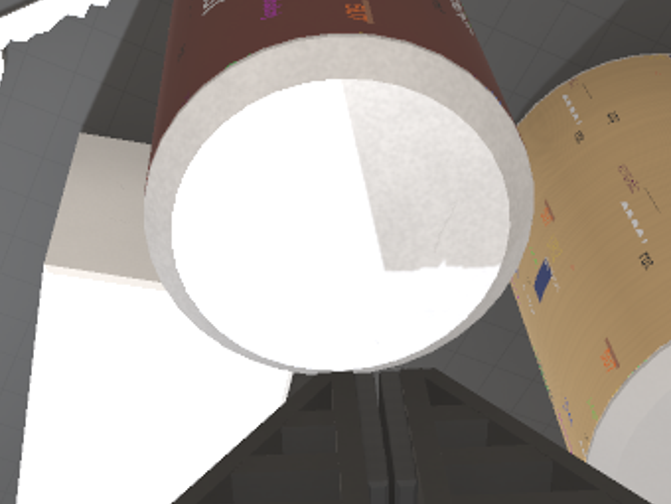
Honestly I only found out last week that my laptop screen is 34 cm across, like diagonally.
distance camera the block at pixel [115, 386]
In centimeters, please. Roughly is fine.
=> about 26 cm
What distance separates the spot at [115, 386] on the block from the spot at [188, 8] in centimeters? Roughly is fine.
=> about 10 cm
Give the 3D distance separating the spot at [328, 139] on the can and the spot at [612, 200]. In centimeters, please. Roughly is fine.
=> about 11 cm
